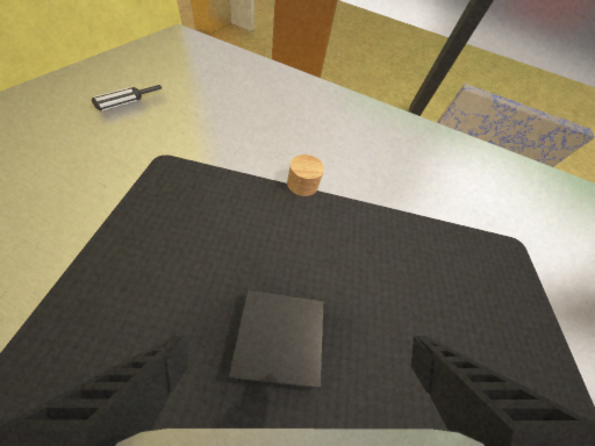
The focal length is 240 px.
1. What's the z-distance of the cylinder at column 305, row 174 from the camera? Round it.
Estimated at 29 centimeters.
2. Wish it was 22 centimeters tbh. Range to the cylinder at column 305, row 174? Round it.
Maybe 29 centimeters.
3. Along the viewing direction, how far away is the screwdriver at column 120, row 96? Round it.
Looks like 35 centimeters.
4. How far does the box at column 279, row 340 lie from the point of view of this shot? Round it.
Roughly 20 centimeters.
